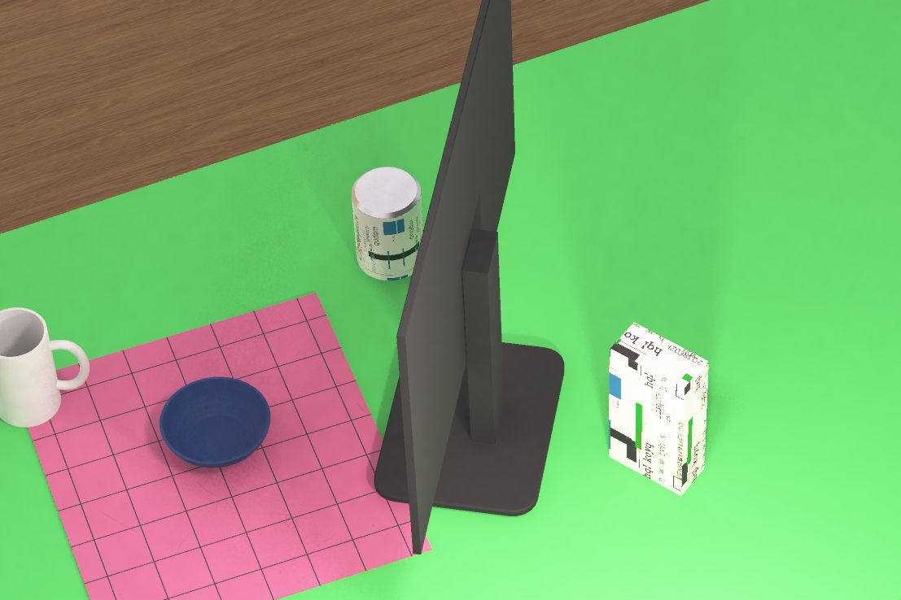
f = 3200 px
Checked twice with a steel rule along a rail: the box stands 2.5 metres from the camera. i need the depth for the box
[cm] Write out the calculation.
Distance from the camera = 250.0 cm (your figure)
There's nothing to calculate: the depth is 250.0 cm.
